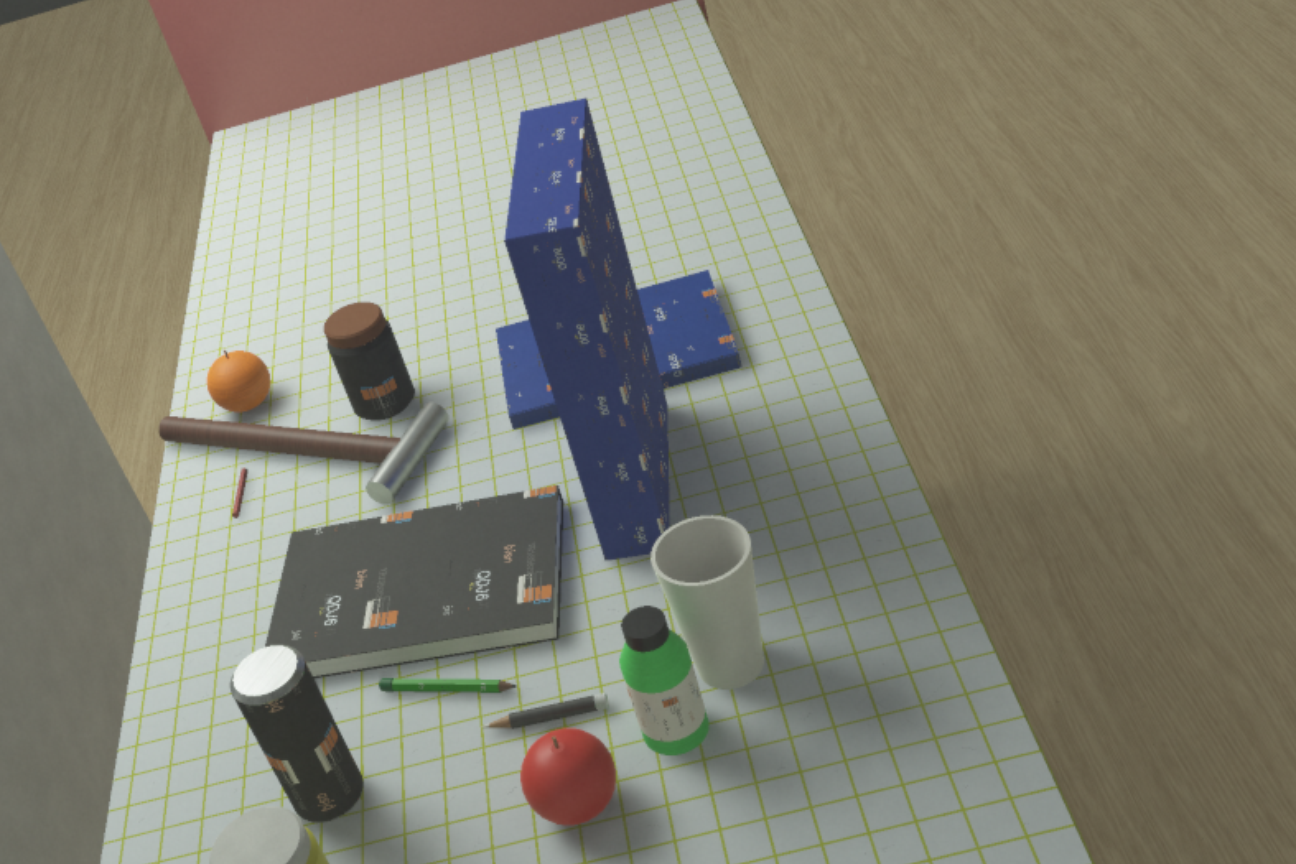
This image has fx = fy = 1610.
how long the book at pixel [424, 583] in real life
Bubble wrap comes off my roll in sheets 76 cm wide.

Approx. 24 cm.

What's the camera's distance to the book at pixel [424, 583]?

Approx. 129.2 cm.

